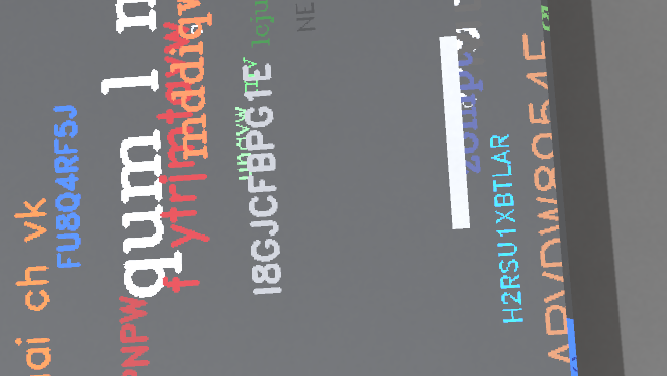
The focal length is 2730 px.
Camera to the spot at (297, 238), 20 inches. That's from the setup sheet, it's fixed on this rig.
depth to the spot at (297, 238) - 20 inches
